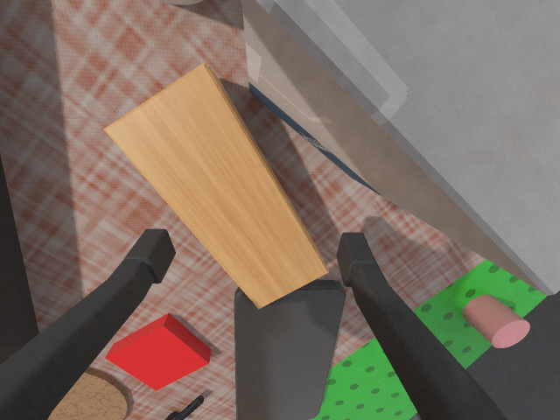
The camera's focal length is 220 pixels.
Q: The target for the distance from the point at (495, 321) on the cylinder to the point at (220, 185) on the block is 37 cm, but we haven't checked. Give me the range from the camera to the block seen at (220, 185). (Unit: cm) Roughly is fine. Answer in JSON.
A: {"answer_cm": 9}
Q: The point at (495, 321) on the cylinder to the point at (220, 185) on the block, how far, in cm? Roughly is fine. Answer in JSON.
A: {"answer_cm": 22}
